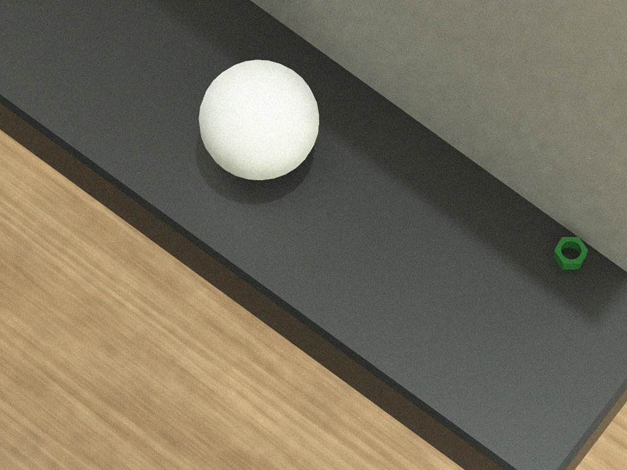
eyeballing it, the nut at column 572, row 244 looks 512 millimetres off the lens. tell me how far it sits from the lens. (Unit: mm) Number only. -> 633
